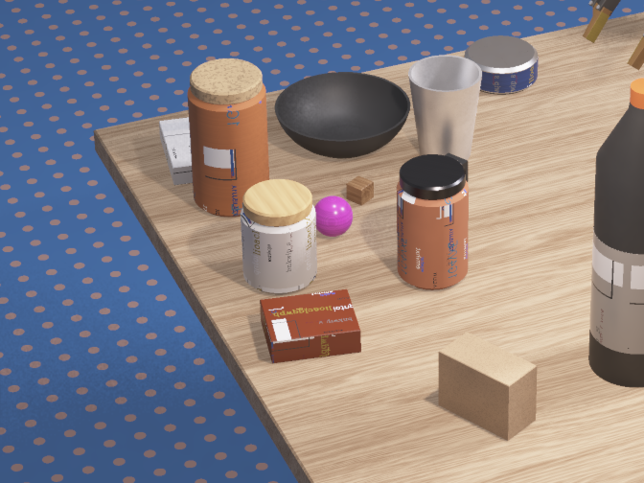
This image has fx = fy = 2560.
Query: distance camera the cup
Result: 9.1 feet.
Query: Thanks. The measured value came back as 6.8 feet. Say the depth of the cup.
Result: 6.8 feet.
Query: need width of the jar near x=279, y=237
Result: 0.2 feet.
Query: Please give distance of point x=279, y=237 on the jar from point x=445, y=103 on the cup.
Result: 0.7 feet.
